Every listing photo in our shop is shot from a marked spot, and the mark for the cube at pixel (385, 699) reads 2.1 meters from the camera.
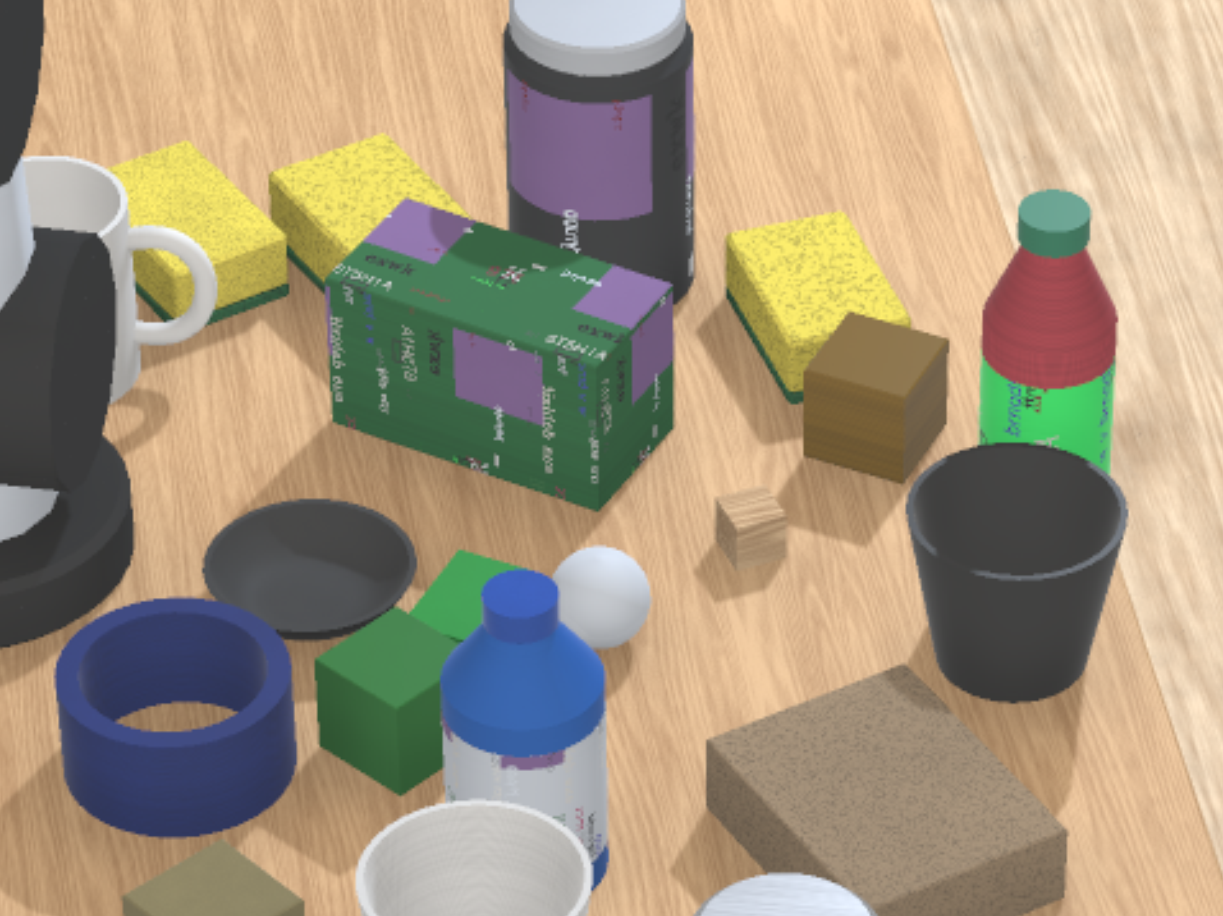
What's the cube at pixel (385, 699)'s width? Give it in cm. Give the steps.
Distance = 210.0 cm (from the question)
Edges: (319, 691), (438, 706)
Apparent size = √((438 - 319)² + (706 - 691)²) = 120 px
Focal length ≈ 6070 px
Real size = distance · apparent size / focal length = 210.0 · 120 / 6070 = 4.2 cm
